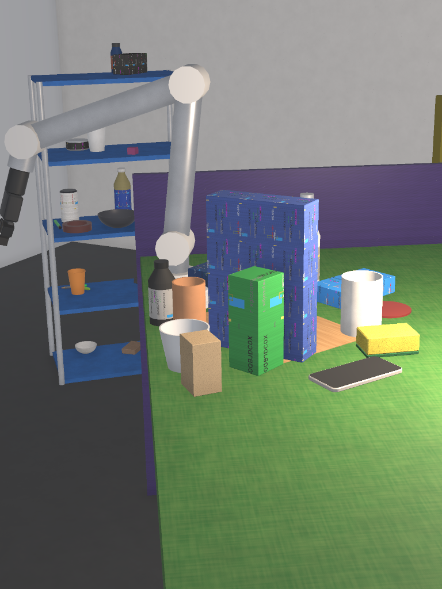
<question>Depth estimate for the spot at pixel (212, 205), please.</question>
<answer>Approx. 1676 mm.</answer>
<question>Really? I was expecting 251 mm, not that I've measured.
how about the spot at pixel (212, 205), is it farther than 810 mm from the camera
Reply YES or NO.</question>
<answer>YES.</answer>
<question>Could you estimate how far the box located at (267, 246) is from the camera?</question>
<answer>Approx. 1640 mm.</answer>
